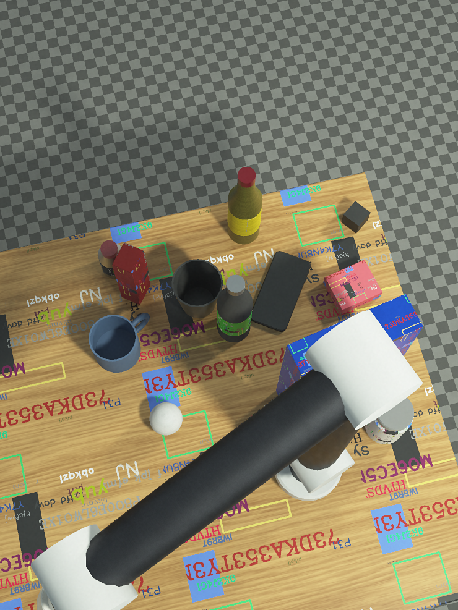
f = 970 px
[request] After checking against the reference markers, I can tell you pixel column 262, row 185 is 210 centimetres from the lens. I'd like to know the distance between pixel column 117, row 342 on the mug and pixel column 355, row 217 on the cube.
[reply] Approx. 38.8 centimetres.
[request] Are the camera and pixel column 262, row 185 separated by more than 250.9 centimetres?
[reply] No.
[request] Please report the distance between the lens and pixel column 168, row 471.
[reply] Approx. 131.8 centimetres.
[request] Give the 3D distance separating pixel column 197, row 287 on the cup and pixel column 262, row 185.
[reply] Approx. 75 centimetres.
